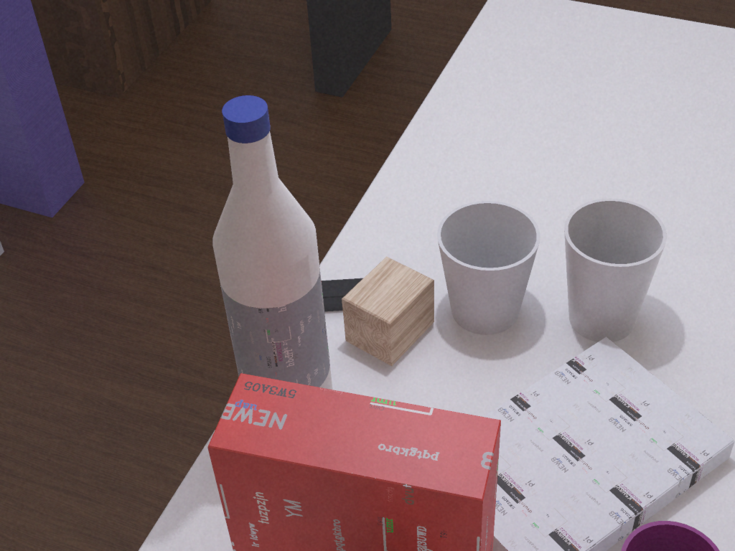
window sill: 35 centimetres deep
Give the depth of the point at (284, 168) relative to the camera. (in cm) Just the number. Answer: 245.8
